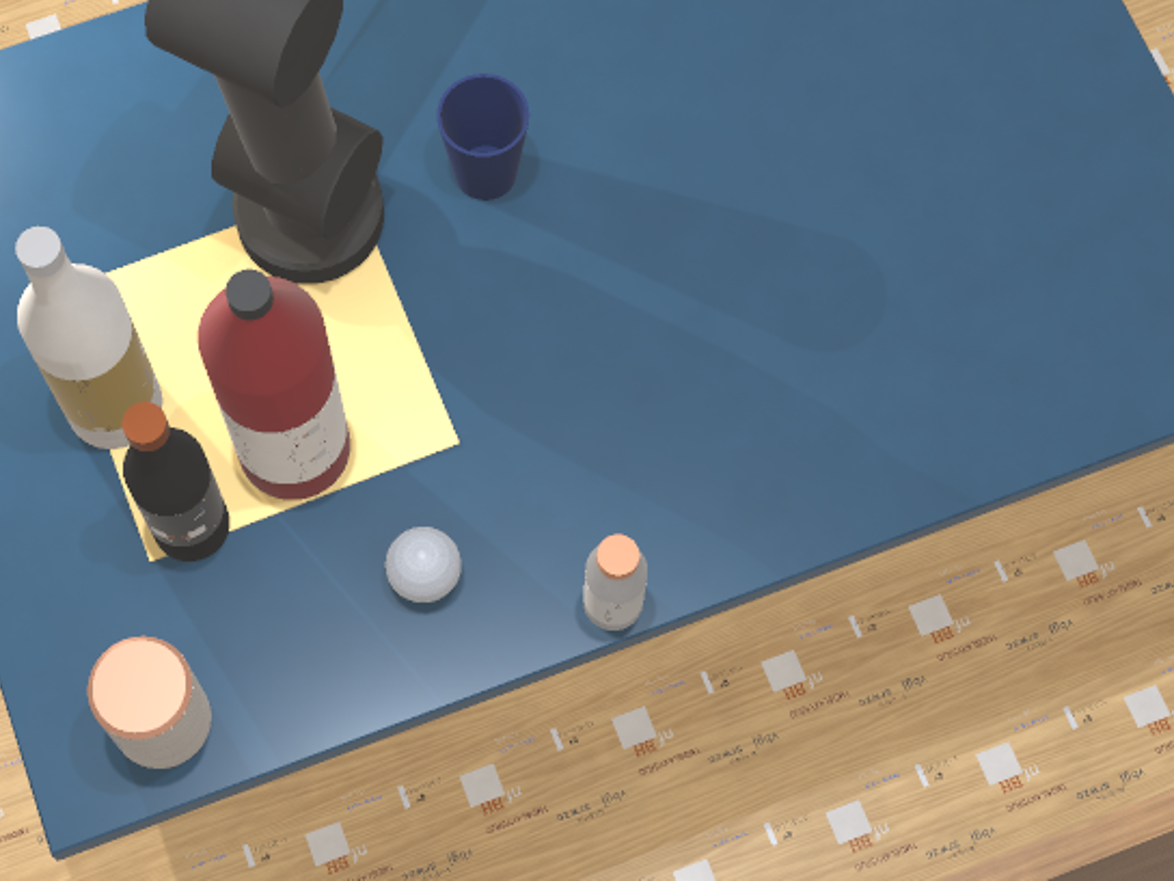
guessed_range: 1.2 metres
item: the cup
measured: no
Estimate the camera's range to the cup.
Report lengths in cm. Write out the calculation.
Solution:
Physical size ≈ 6.4 cm
Opposite edges: (443, 137), (523, 137)
Size in pixels = 523 - 443 = 80 px
Focal length ≈ 2340 px
Depth = focal length · physical size / size in pixels = 2340 · 6.4 / 80 = 187.2 cm
